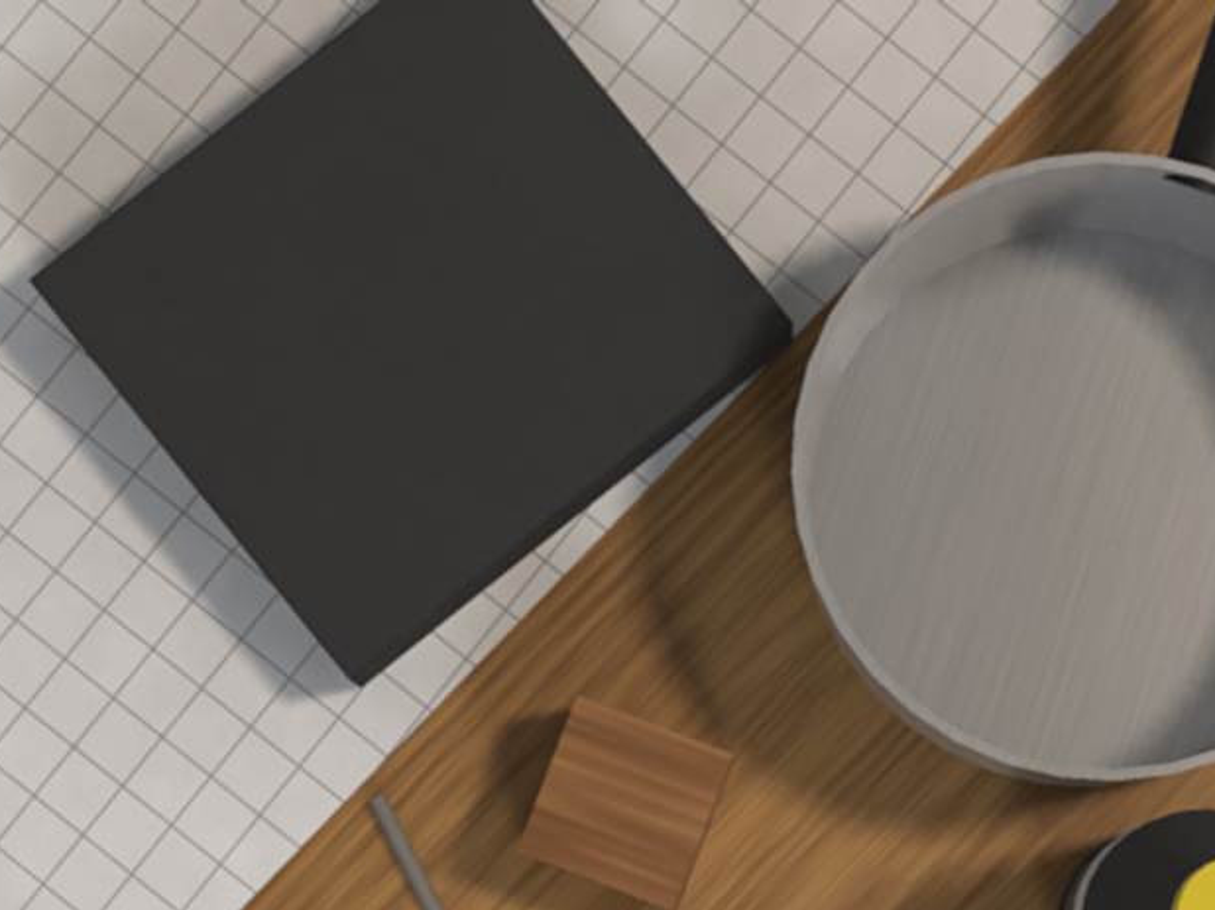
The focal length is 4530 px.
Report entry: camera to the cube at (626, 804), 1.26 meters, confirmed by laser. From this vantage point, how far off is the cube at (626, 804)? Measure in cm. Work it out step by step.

Depth = 126.0 cm (as stated)
There's nothing to calculate: the depth is 126.0 cm.
